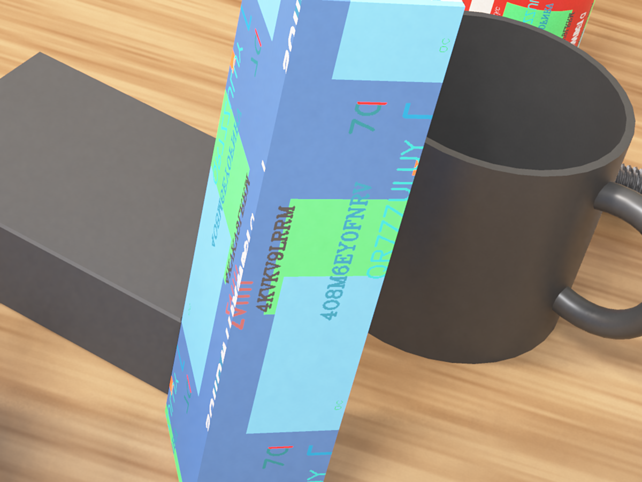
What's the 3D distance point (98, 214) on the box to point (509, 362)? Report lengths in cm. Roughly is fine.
15
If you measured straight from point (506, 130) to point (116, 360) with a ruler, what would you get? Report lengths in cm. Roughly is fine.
17
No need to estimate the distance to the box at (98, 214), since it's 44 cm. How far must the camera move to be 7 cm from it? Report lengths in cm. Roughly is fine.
37
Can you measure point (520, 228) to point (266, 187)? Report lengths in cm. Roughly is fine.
13
